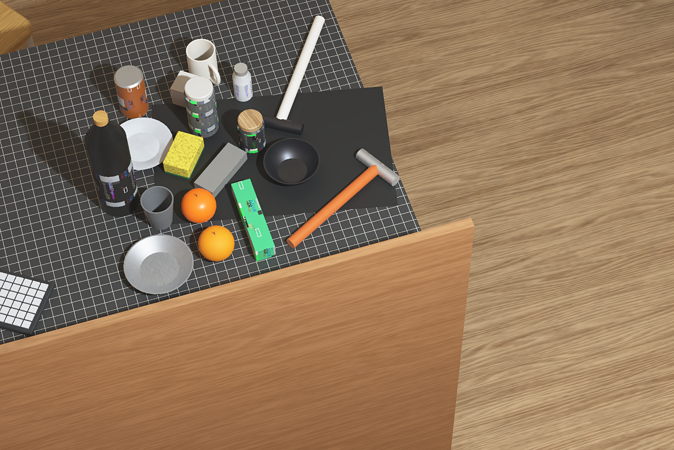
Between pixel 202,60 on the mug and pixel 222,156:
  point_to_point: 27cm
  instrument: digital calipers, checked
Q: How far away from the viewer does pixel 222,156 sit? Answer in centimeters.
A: 332 cm.
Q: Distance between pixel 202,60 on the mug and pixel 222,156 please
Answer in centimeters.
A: 27 cm.
